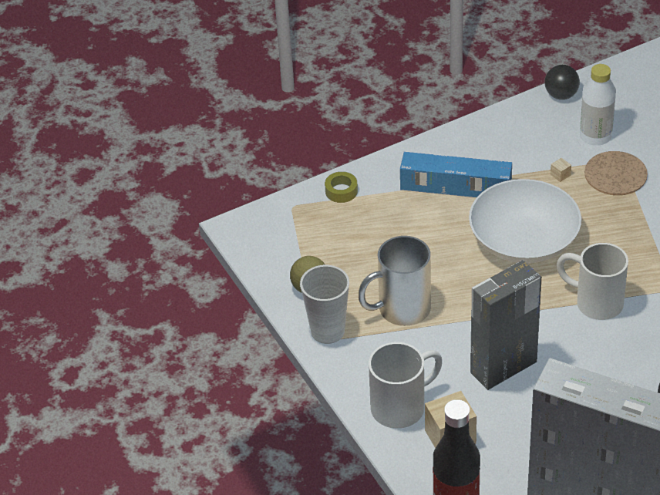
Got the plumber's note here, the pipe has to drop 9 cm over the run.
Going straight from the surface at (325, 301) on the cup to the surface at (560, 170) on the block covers 50 cm.
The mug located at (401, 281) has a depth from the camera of 263 cm.
